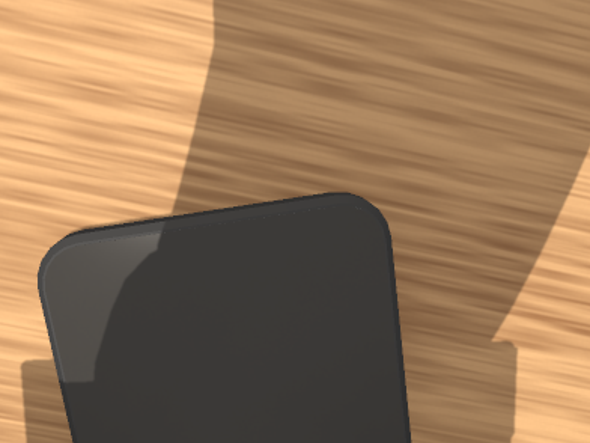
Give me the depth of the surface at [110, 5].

12.1 centimeters

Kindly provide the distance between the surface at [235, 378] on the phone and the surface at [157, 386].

1.7 centimeters

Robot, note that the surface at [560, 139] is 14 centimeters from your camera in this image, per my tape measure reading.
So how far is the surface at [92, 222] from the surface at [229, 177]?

3.2 centimeters

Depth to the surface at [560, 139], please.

14 centimeters

